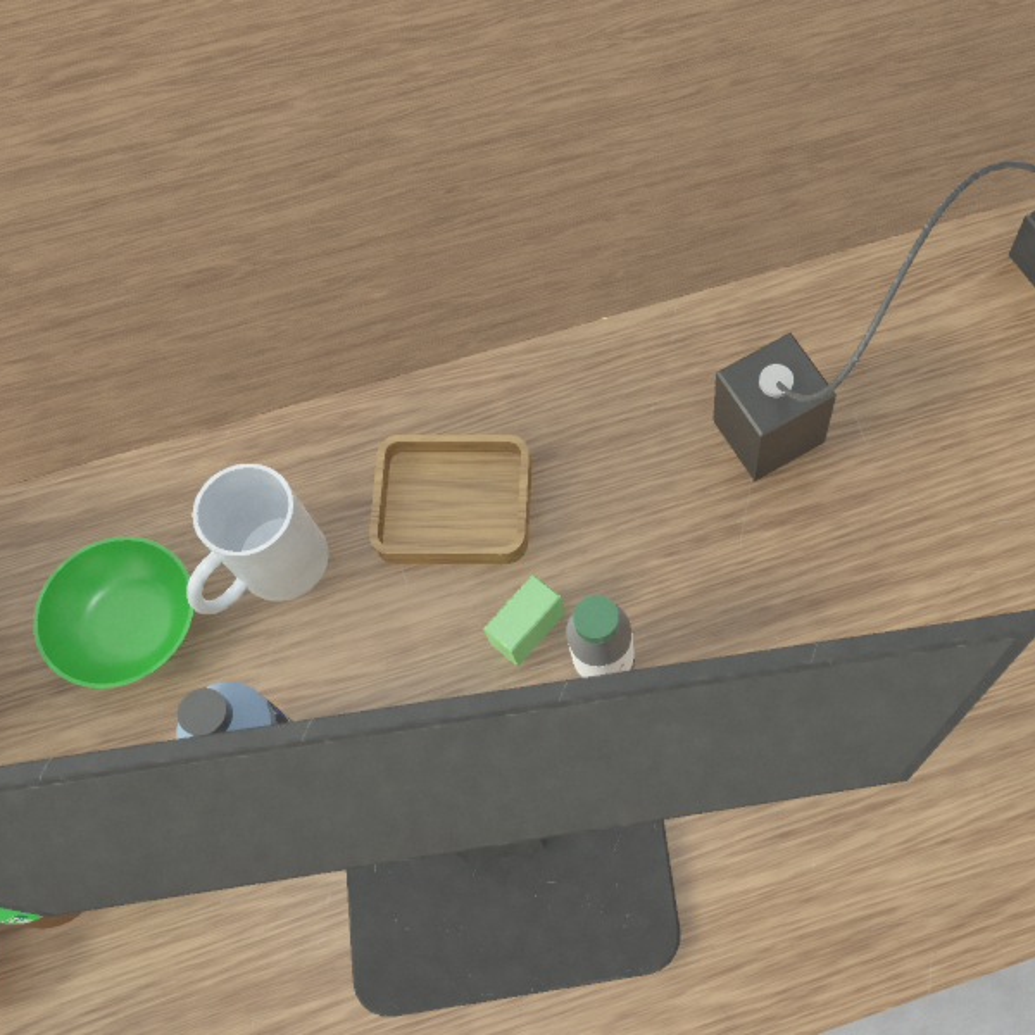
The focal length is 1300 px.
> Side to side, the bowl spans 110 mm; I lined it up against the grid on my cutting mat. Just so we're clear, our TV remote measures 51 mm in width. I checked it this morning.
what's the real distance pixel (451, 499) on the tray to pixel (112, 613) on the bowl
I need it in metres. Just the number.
0.263
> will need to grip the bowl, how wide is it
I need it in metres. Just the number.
0.11
